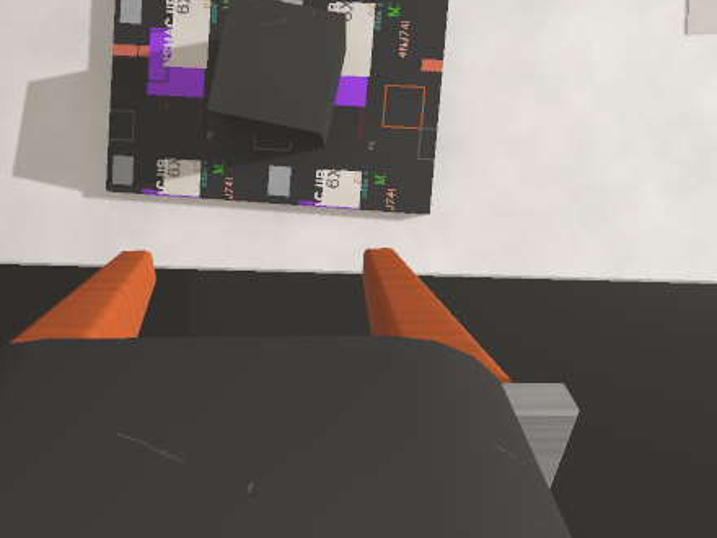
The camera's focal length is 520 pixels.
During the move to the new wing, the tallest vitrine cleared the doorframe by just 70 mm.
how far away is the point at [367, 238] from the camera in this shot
roughly 342 mm
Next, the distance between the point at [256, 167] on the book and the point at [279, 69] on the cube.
roughly 79 mm
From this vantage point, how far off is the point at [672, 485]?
roughly 1097 mm
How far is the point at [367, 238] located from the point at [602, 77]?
roughly 175 mm
